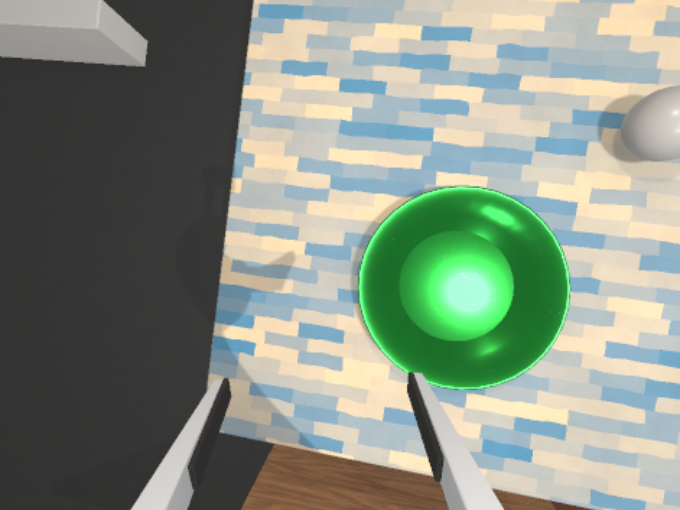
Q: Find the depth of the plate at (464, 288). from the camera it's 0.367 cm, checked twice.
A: I think there's been a mix-up: it looks like 0.367 meters, not 0.367 cm.
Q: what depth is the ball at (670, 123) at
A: ~0.293 meters
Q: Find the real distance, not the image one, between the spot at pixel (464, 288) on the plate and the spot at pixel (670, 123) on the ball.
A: ~0.225 meters
